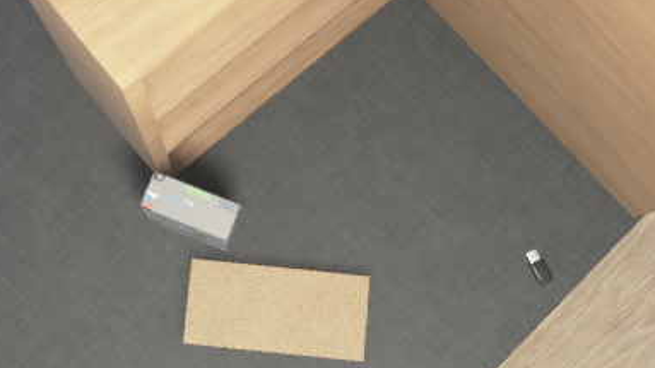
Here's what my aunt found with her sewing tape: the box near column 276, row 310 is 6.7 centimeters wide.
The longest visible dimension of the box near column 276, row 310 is 14.2 centimeters.
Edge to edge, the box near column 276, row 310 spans 6.7 centimeters.
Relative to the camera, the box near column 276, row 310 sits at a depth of 88.2 centimeters.
